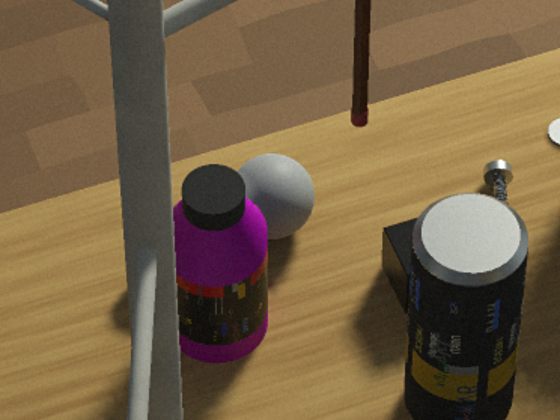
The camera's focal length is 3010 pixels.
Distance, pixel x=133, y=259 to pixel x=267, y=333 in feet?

About 0.9 ft.

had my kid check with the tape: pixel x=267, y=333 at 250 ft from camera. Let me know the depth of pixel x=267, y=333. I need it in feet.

I think there's been a mix-up: it looks like 4.9 ft, not 250 ft.

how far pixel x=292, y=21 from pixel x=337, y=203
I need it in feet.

About 3.5 ft.

